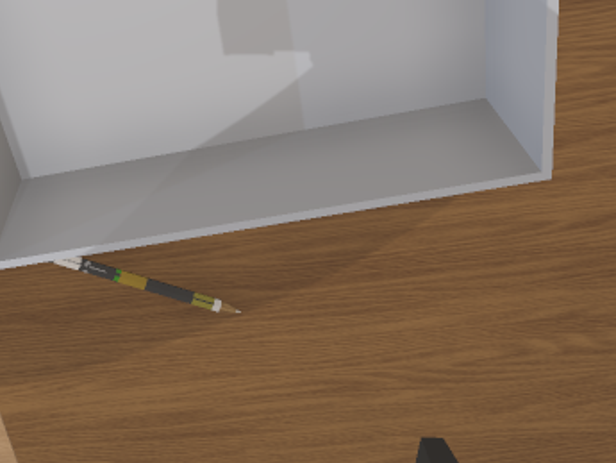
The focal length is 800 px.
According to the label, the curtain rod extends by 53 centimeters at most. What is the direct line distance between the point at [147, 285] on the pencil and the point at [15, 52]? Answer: About 16 centimeters.
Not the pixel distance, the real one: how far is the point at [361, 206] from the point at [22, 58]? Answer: Roughly 18.8 centimeters.
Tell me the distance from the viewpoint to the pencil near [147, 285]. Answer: Depth: 47.6 centimeters.
